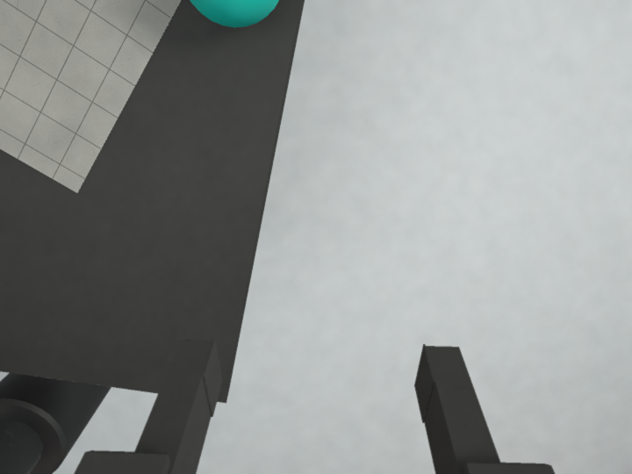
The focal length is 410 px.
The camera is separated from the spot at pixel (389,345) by 1.334 m.
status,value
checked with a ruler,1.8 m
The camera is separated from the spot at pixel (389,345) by 1.8 m.
